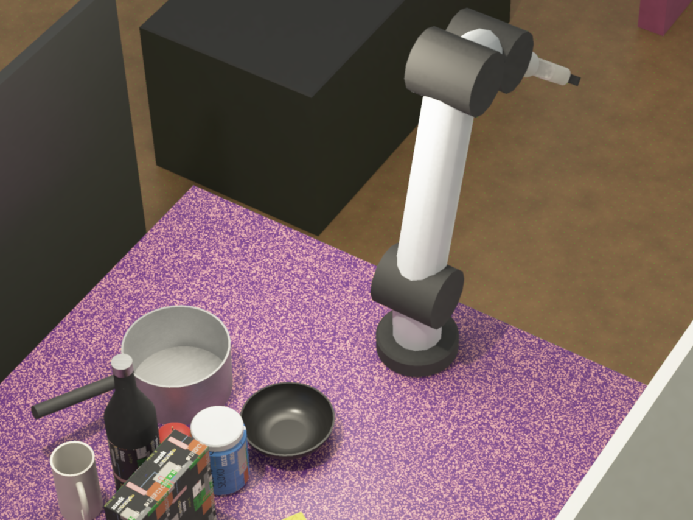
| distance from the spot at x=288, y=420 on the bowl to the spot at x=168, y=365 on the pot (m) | 0.23 |
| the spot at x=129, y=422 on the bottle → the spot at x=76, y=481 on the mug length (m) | 0.14 |
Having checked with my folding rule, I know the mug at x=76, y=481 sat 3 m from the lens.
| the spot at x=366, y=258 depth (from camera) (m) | 4.58 |
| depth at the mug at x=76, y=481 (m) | 3 |
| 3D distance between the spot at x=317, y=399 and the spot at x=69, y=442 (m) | 0.4 |
